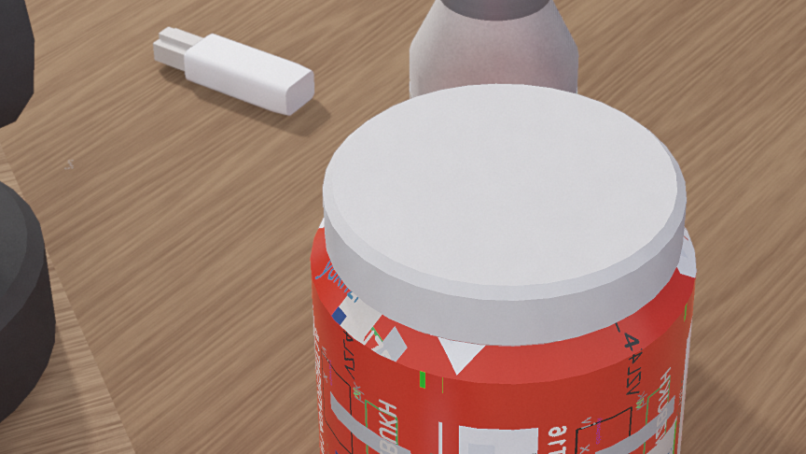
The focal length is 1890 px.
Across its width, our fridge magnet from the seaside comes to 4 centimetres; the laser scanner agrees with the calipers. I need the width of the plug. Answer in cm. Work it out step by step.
Depth ~ 62.0 cm
Edge pixels: (224, 93), (242, 44)
Span in pixels = sqrt((242 - 224)**2 + (93 - 44)**2) = 52 px
Real span = depth * span in pixels / focal length = 62.0 * 52 / 1890 = 1.7 cm
